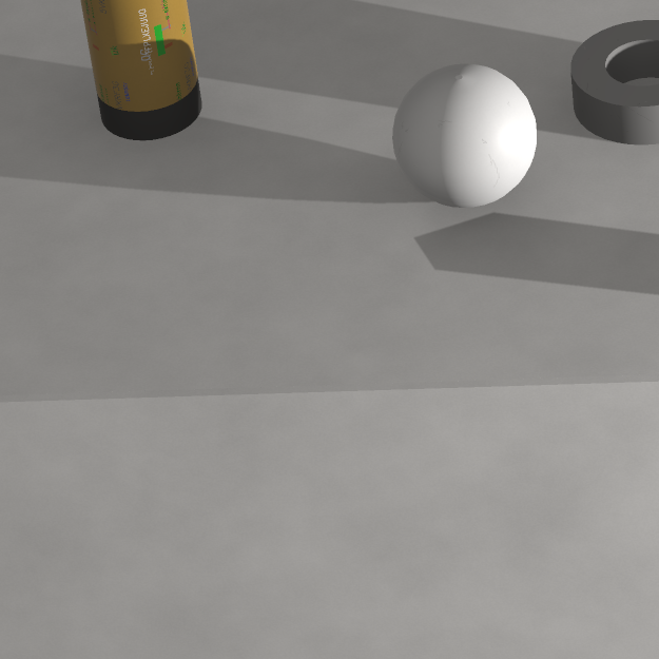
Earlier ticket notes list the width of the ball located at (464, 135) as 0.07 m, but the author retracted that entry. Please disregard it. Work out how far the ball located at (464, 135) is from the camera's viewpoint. Depth: 1.49 m.
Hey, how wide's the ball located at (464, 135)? It measures about 0.06 m.
